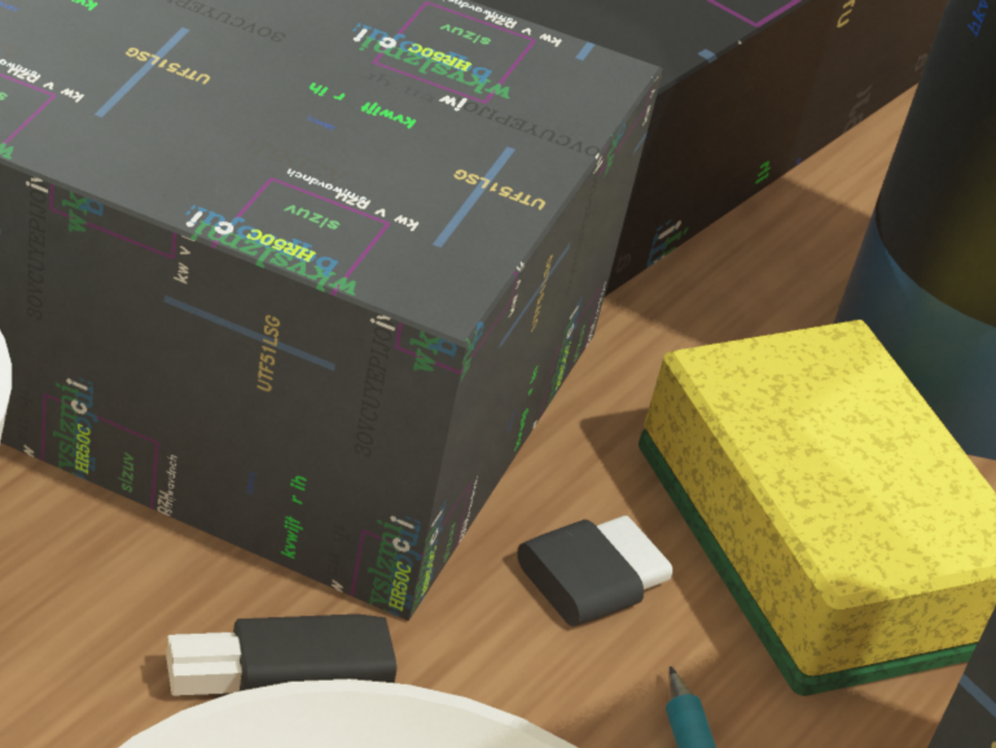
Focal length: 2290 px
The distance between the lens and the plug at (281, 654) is 49.5 centimeters.
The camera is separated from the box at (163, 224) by 48.1 centimeters.
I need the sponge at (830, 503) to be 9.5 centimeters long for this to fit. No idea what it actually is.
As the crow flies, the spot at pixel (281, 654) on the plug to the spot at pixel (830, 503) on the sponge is 12.9 centimeters.
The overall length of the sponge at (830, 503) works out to 9 centimeters.
